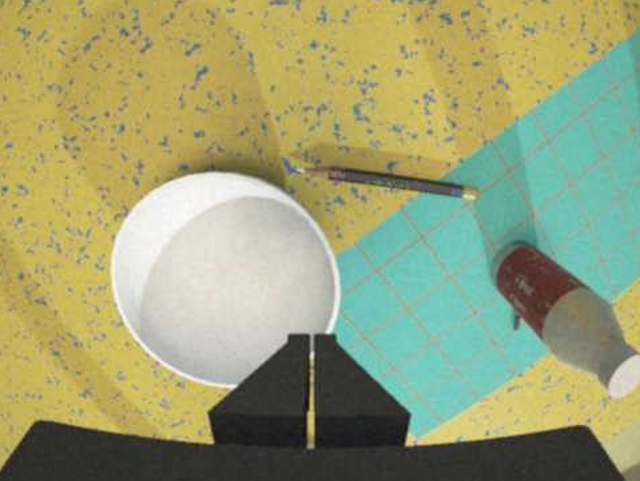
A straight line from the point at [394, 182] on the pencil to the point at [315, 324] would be 0.12 meters long.
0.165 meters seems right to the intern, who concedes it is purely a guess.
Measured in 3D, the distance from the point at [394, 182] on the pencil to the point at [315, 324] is 0.12 meters.
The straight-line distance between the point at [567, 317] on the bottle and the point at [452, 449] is 0.19 meters.
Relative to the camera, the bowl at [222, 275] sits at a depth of 0.325 meters.
